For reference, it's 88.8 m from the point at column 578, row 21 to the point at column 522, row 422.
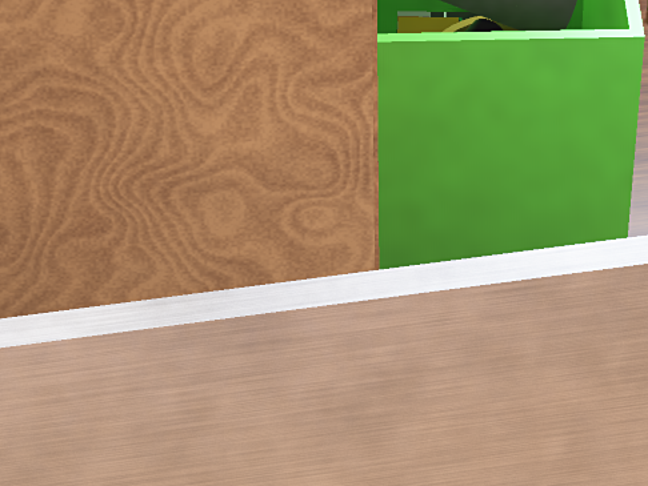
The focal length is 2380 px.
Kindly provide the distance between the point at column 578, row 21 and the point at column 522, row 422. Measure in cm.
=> It looks closer to 88.8 cm, so I'd double-check that 88.8 m.
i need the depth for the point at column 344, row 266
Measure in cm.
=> 144.2 cm
